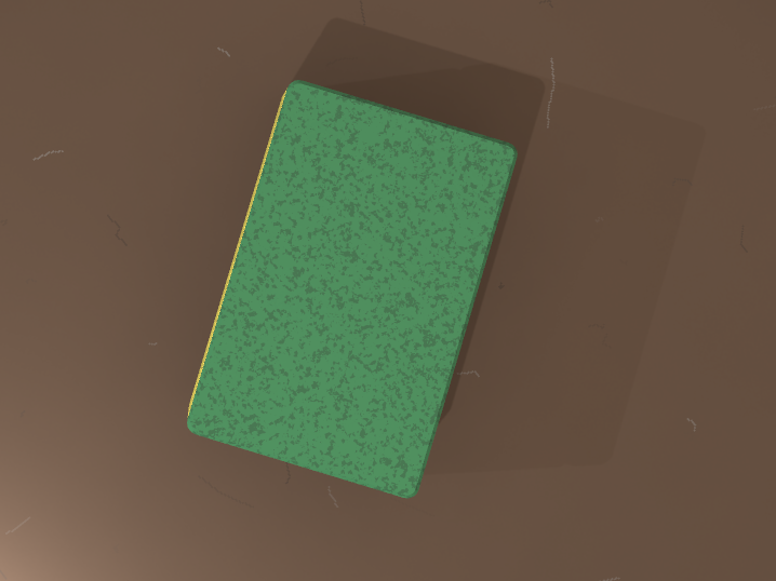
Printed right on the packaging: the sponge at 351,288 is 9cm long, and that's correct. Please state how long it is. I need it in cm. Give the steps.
Real span = 9.0 cm (as stated)
Answer: 9.0 cm
